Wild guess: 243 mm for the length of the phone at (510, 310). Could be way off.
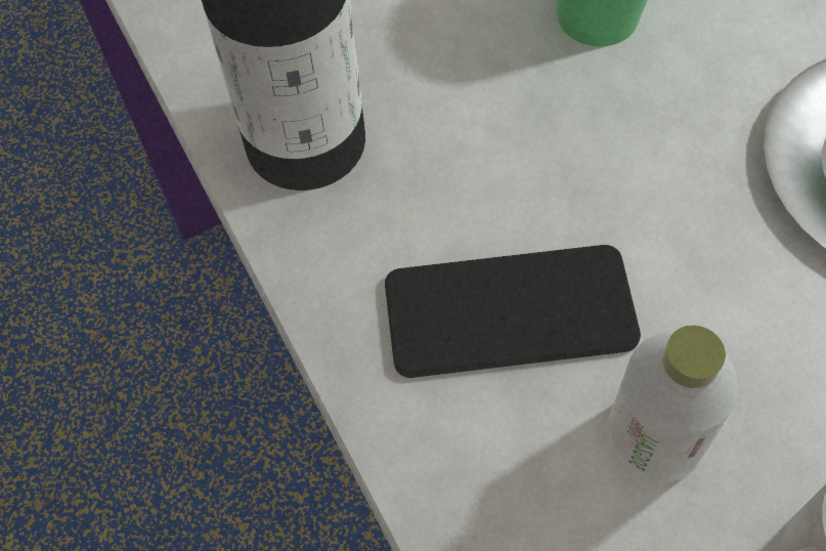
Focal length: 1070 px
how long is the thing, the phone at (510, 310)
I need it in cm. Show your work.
Distance ~ 69.5 cm
Endpoints: (389, 325), (630, 296)
Apparent size = sqrt((630 - 389)**2 + (325 - 296)**2) = 243 px
Real size = distance * apparent size / focal length = 69.5 * 243 / 1070 = 15.8 cm
